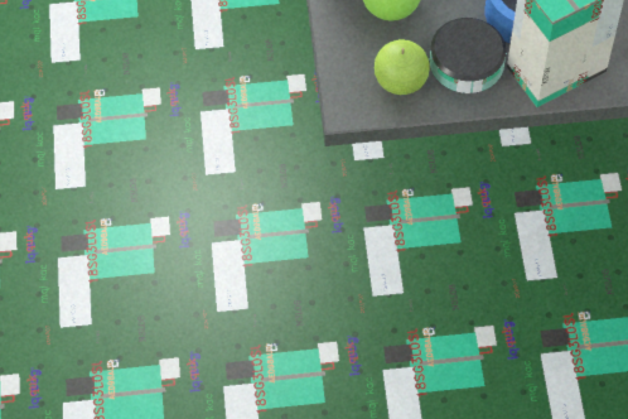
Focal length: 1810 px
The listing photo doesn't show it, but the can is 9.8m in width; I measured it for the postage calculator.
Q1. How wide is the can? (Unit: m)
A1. That 9.8m doesn't fit this picture. I'd estimate 0.08m.

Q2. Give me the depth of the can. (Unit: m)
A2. 2.03m

